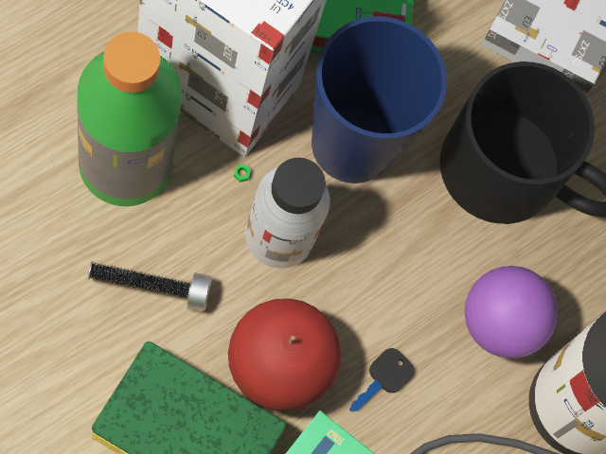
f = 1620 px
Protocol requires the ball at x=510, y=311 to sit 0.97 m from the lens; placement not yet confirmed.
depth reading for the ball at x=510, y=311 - 0.96 m
